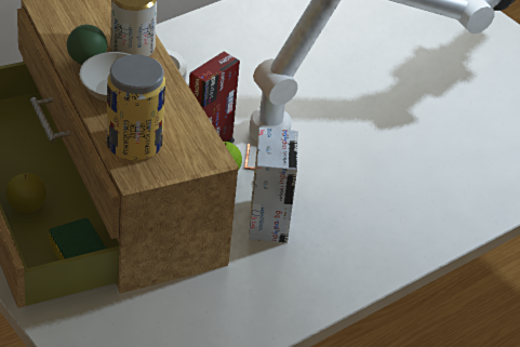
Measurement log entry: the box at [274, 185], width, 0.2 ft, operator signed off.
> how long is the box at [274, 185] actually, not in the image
0.6 ft
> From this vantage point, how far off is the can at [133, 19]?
6.7 ft
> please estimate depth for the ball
6.7 ft
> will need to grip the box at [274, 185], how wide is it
0.2 ft
